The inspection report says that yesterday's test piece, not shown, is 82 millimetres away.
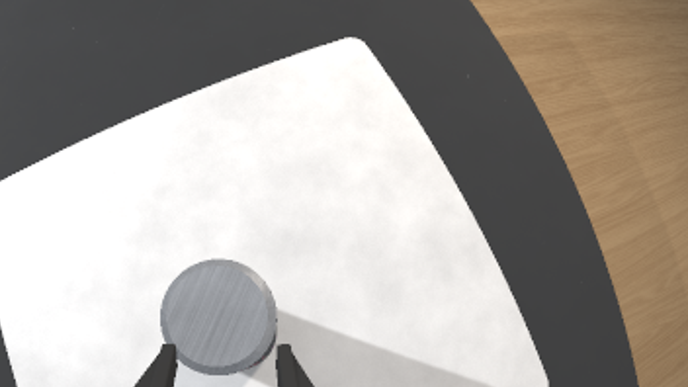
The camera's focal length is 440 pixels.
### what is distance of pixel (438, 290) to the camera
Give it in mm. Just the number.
337

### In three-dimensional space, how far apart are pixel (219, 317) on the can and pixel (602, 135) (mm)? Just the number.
1810

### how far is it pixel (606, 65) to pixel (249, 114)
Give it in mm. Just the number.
1959

